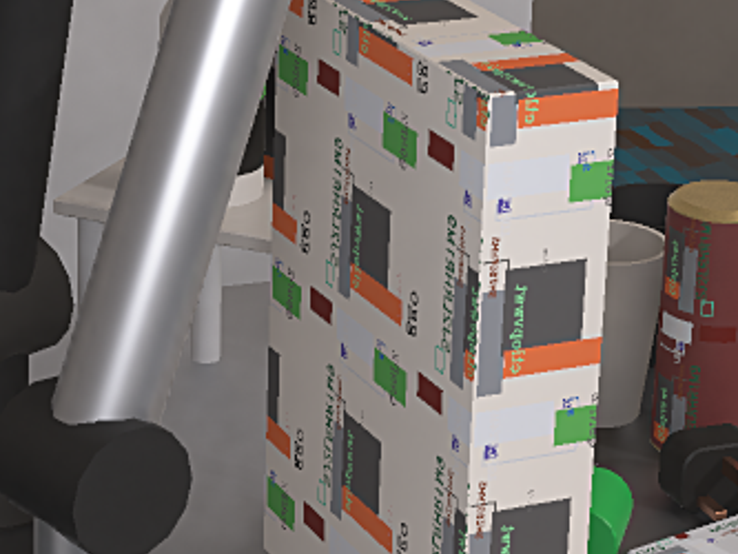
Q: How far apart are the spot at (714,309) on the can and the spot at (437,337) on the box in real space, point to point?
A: Approximately 0.295 meters.
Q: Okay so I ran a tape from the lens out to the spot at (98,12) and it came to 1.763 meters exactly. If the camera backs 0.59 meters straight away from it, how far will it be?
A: 2.353 meters.
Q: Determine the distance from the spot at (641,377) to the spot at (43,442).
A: Approximately 0.489 meters.
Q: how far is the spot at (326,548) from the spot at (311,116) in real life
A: Approximately 0.191 meters.
